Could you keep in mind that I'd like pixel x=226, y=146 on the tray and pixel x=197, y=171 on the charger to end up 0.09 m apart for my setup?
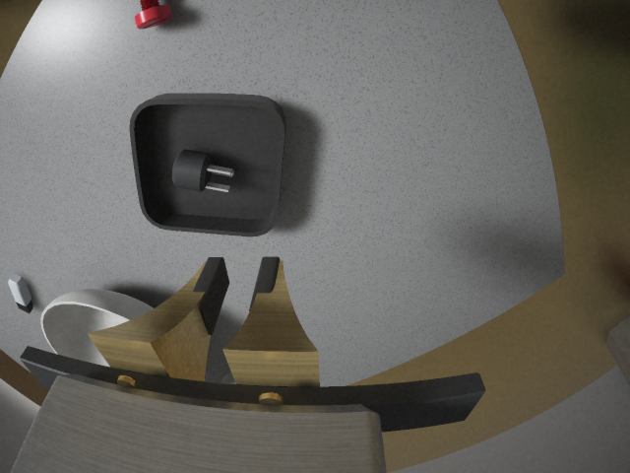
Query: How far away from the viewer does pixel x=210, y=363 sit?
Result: Roughly 0.355 m.
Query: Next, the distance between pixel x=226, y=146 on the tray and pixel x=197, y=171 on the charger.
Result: Roughly 0.03 m.
